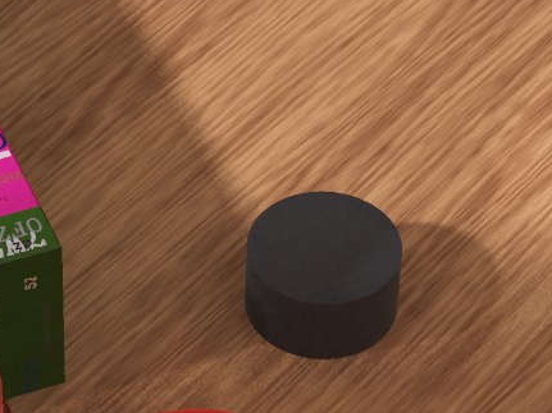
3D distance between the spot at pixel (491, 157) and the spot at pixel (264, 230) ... 9 cm
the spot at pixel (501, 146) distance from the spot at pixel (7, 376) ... 17.7 cm
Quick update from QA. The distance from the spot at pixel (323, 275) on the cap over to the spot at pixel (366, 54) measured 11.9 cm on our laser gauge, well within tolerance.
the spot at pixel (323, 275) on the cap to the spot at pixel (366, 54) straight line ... 11.9 cm
